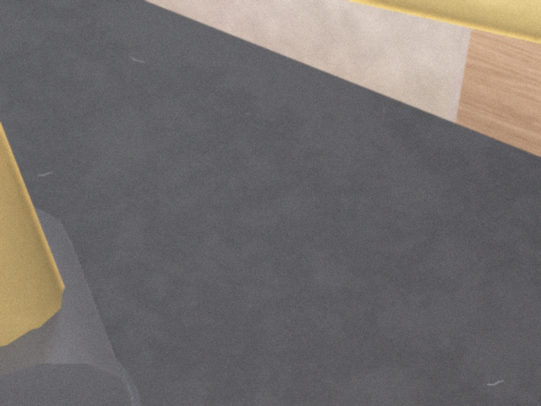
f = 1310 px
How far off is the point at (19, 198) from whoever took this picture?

About 55.9 cm.

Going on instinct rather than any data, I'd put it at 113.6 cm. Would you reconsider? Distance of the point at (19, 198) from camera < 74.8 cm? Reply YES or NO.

YES

